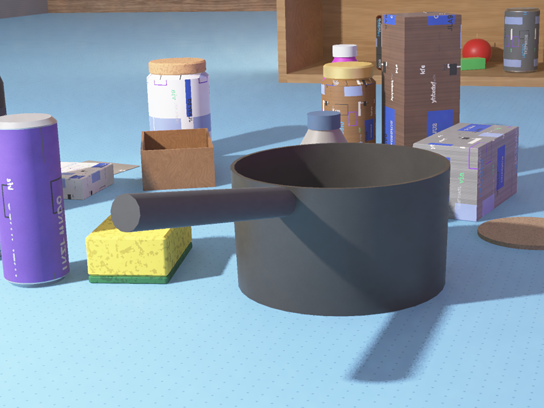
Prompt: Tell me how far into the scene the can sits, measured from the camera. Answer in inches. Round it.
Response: Roughly 30 inches.

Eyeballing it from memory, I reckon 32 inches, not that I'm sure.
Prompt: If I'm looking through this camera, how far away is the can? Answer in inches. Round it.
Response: Roughly 30 inches from the viewpoint.

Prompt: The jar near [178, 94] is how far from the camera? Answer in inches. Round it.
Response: 48 inches.

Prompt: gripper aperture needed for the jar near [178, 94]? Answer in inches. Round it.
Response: About 3 inches across.

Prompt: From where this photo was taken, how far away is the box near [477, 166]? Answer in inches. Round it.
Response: It's 36 inches away.

